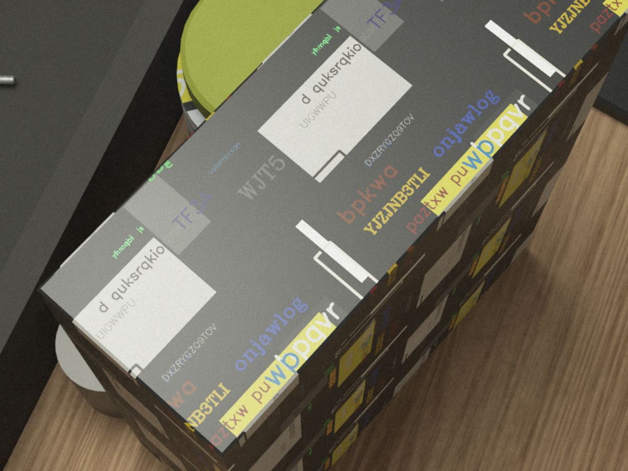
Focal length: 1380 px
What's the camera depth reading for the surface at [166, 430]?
roughly 15.6in
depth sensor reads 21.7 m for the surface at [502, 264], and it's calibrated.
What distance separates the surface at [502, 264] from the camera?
21.7 m can't be right. It looks like about 21.7in.
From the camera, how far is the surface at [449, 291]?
roughly 18.6in
